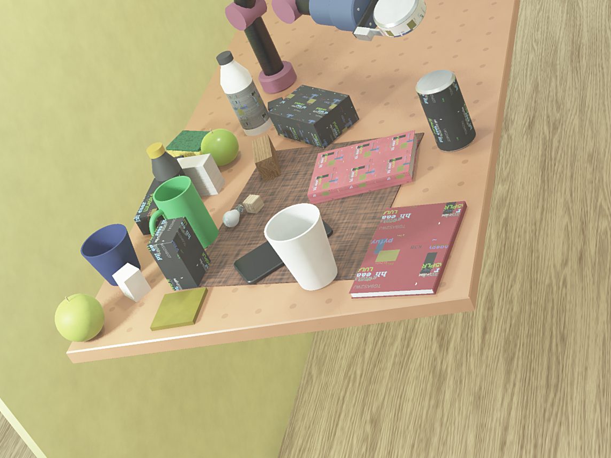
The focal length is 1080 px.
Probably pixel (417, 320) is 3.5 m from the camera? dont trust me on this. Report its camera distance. 2.94 m
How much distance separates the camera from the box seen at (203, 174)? 1.92 m
